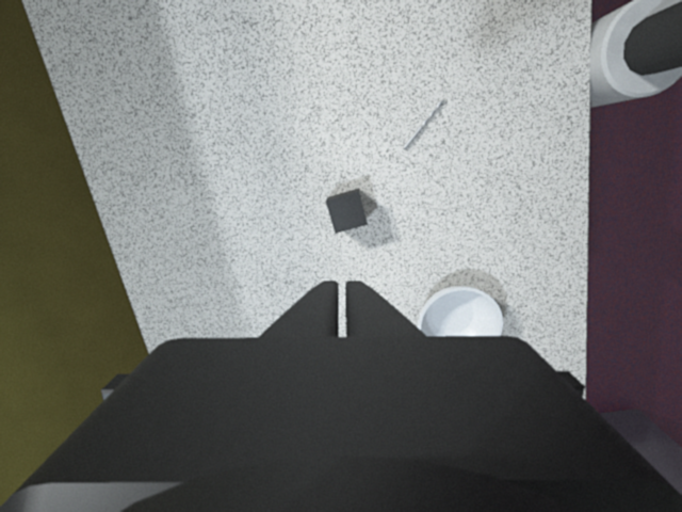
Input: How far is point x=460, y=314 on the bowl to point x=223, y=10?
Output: 42.4 centimeters
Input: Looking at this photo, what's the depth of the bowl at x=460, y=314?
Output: 43.7 centimeters
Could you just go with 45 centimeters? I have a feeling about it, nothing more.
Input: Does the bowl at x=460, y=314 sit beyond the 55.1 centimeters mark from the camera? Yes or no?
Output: no
